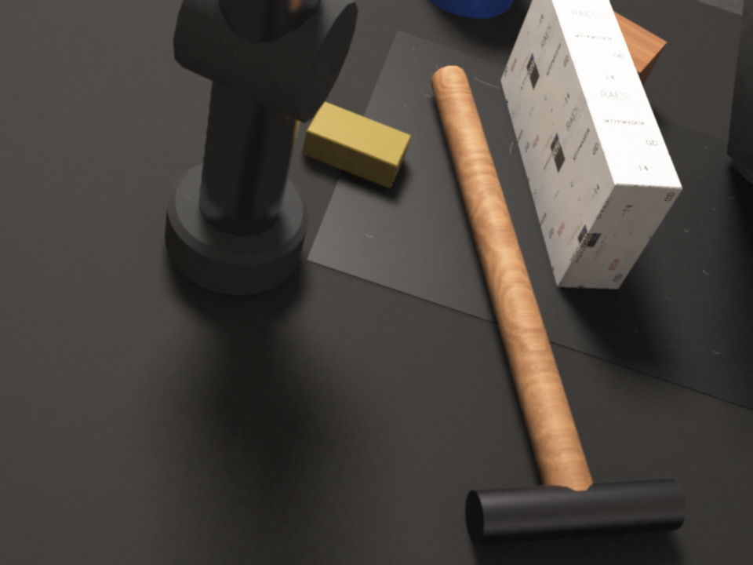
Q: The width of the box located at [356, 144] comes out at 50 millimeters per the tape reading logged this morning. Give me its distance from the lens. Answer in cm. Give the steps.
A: Actual size = 5.0 cm, as given
Edges: (345, 170), (365, 118)
Size in the image = √((365 - 345)² + (170 - 118)²) = 56 px
Focal length ≈ 1040 px
Depth = focal length · actual size / size in the image = 1040 · 5.0 / 56 = 92.9 cm
